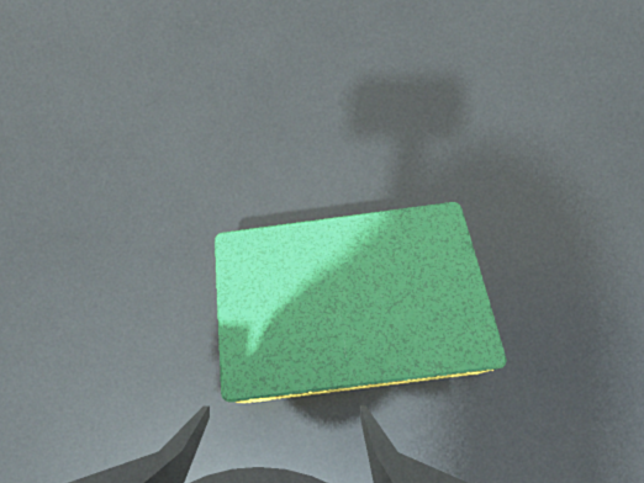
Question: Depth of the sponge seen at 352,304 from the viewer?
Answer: 17 centimetres or so.

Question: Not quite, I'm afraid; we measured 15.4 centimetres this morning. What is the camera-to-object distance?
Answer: According to the information above, 15.4 centimetres.

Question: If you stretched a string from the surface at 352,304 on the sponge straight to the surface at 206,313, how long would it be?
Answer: I get 6.7 centimetres.

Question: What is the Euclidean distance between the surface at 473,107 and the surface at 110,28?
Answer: I get 21.7 centimetres.

